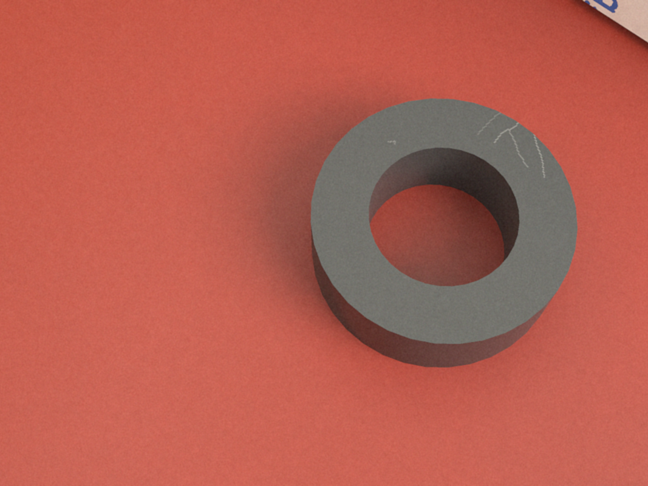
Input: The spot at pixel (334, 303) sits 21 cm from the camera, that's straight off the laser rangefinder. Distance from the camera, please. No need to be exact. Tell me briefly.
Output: According to the information above, 21 cm.
